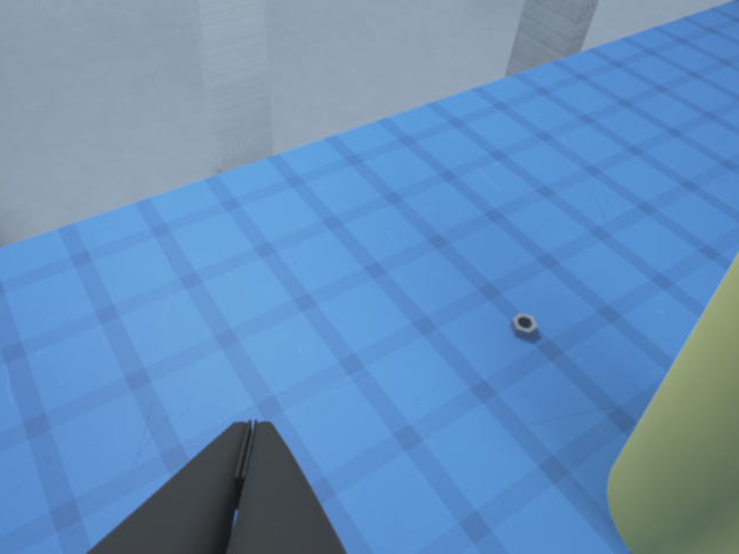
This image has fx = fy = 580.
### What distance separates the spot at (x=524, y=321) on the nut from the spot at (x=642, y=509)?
9.4 cm

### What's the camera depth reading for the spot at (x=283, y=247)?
28.2 cm

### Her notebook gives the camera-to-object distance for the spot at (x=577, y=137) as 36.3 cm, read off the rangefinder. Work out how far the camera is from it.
36.3 cm

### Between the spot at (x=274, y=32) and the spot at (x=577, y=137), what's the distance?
209.1 cm

